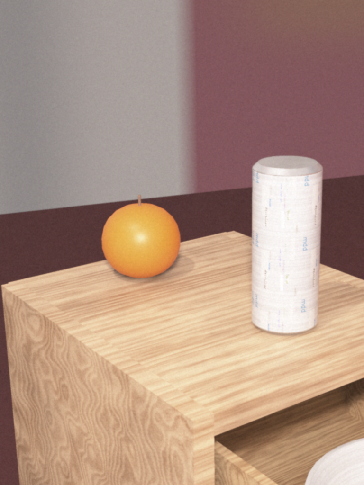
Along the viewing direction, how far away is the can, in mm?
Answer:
637
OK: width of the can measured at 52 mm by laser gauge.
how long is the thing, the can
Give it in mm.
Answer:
140
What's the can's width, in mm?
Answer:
52
